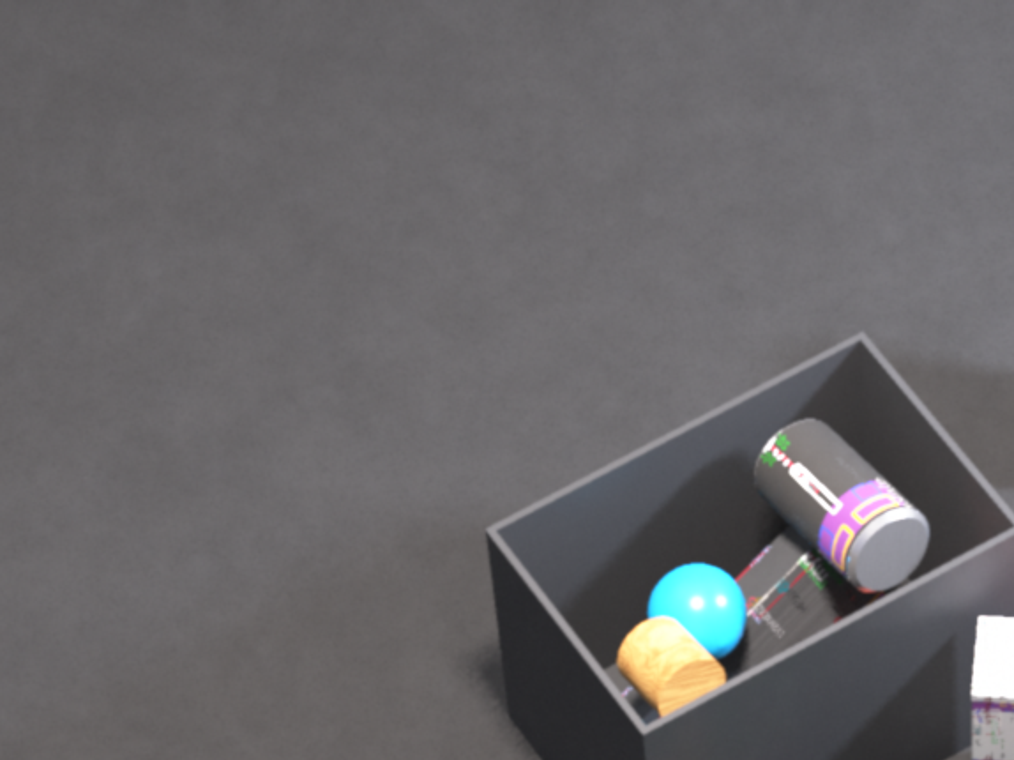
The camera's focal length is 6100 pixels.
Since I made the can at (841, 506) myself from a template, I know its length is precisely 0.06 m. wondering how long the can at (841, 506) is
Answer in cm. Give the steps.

True span = 6.0 cm, as given
So the length is 6.0 cm.
